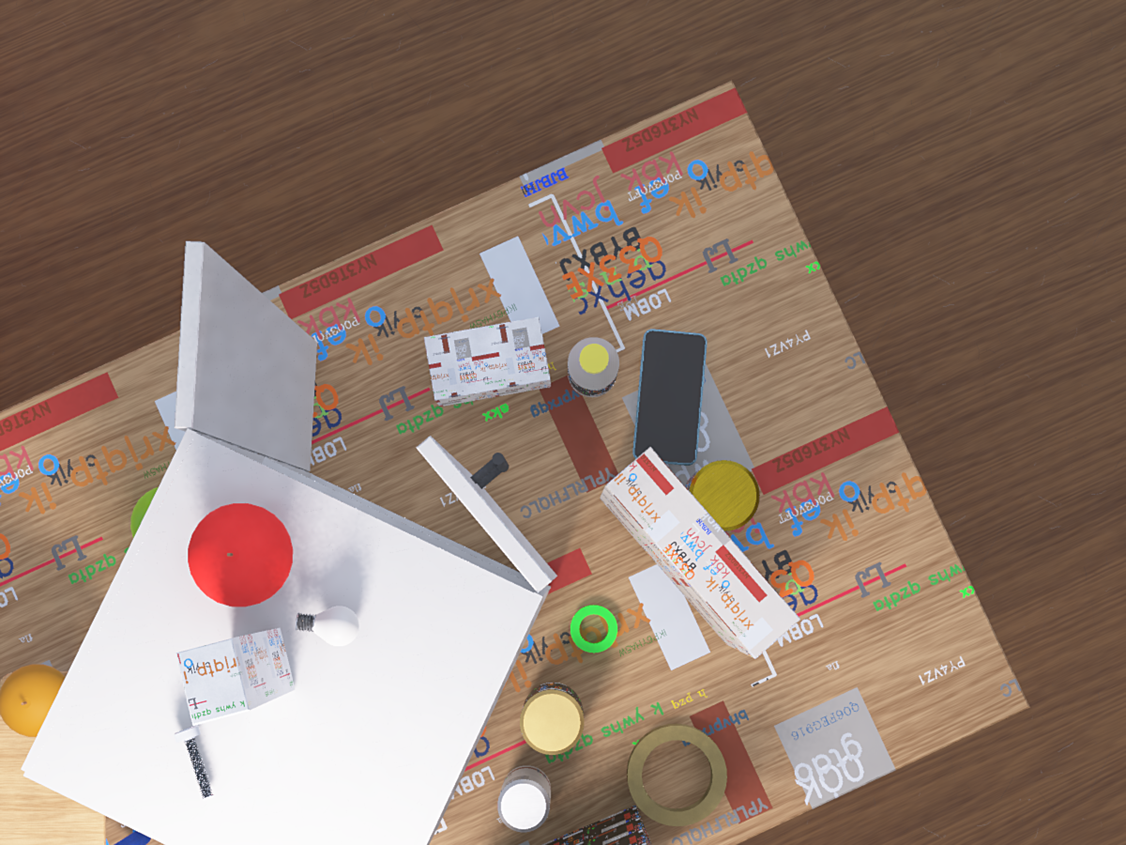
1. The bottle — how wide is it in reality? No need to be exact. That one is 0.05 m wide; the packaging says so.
It's 0.05 m, as stated.
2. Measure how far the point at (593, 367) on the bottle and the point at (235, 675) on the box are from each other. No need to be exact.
It comes to 0.72 m.
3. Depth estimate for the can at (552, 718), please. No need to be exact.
It's 1.71 m away.
